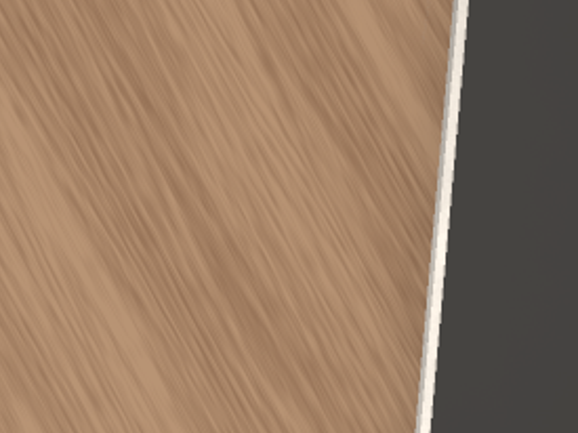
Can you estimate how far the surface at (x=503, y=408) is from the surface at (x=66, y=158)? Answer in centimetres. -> 12.3
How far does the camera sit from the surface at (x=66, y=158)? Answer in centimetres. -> 22.1
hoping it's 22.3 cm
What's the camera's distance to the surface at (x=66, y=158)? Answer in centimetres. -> 22.1
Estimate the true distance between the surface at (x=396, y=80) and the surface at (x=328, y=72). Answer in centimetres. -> 1.7
